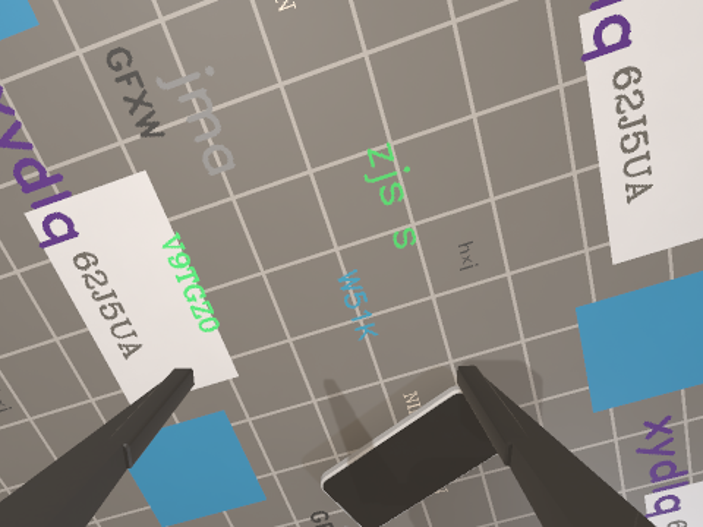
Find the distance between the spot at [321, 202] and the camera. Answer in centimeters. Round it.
24 centimeters

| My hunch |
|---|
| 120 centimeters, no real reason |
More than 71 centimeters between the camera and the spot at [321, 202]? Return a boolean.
false

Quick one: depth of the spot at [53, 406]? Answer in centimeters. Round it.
27 centimeters

